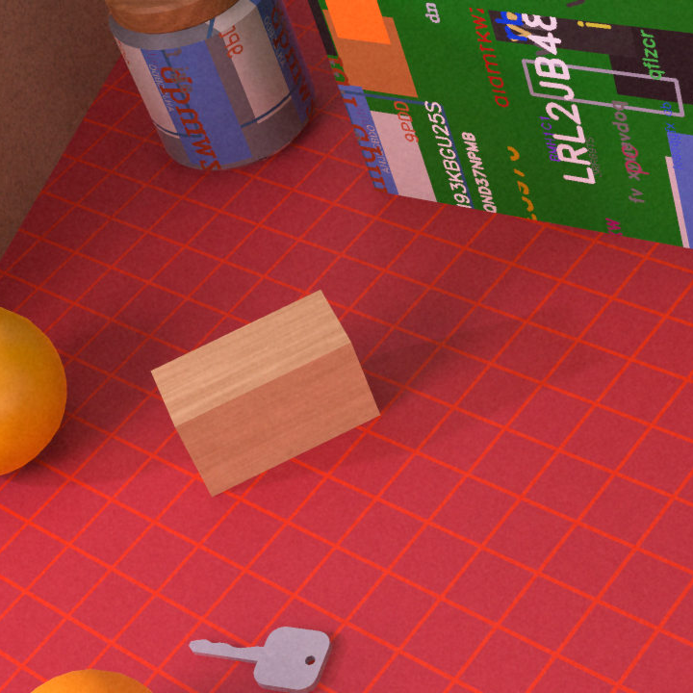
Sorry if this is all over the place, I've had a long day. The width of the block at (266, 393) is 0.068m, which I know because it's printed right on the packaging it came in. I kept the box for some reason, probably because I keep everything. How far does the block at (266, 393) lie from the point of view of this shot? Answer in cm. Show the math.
Physical span ≈ 6.8 cm (as stated)
Edges: (179, 435), (353, 350)
Apparent span = √((353 - 179)² + (435 - 350)²) = 194 px
Focal length ≈ 1760 px
Depth = focal length · physical span / apparent span = 1760 · 6.8 / 194 = 61.7 cm
